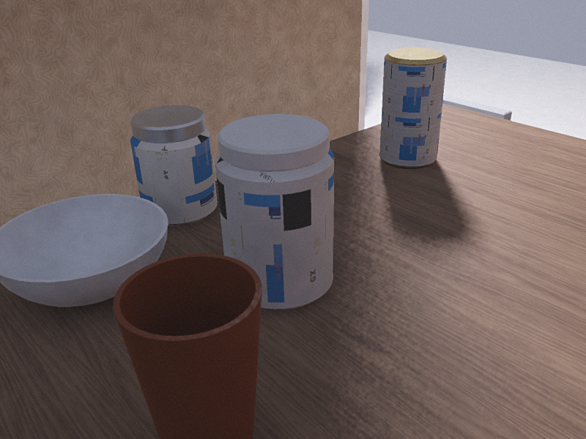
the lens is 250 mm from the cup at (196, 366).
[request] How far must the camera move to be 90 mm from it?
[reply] 160 mm
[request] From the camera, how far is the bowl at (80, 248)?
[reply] about 494 mm
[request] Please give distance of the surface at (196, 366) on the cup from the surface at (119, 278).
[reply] about 174 mm
